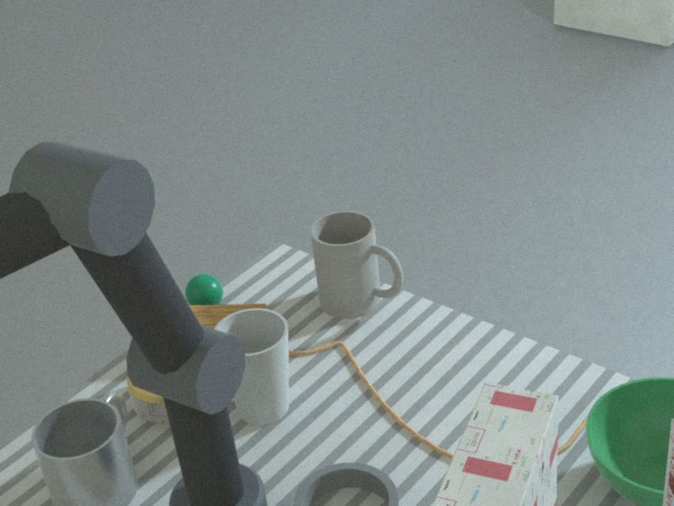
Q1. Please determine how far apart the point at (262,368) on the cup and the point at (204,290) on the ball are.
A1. Looks like 21.4 cm.

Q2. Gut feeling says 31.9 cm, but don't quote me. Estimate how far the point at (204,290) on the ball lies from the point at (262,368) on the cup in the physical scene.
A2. Close to 21.4 cm.

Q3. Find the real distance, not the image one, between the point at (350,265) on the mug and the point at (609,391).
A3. Looks like 31.5 cm.

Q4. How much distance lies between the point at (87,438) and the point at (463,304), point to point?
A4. Estimated: 144.1 cm.

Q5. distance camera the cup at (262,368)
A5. Somewhere near 101.5 cm.

